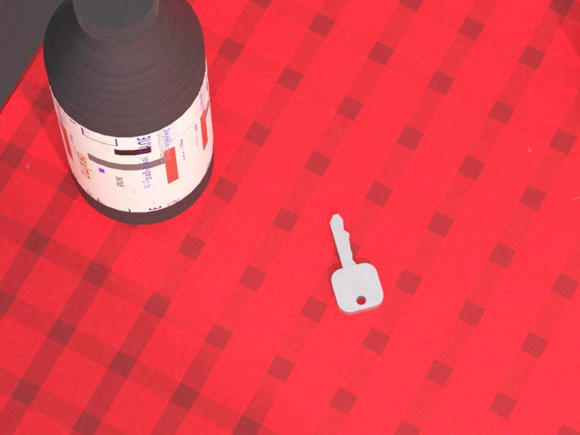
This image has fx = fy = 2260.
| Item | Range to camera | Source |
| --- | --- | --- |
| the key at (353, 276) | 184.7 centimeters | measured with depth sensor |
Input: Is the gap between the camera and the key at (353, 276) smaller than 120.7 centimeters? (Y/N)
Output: N.
